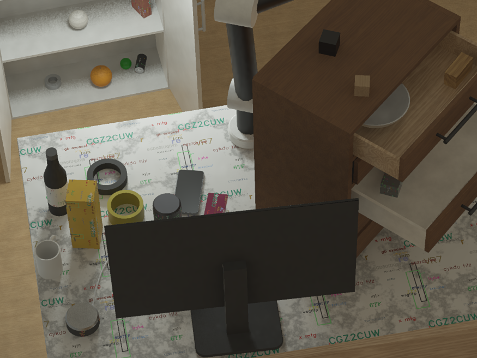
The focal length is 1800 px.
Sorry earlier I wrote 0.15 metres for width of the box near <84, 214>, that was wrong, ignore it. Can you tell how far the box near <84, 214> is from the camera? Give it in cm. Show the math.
True span ≈ 8.7 cm
Edges: (67, 216), (100, 212)
Span in pixels = √((100 - 67)² + (216 - 212)²) = 33 px
Distance = focal length · true span / span in pixels = 1800 · 8.7 / 33 = 474.5 cm
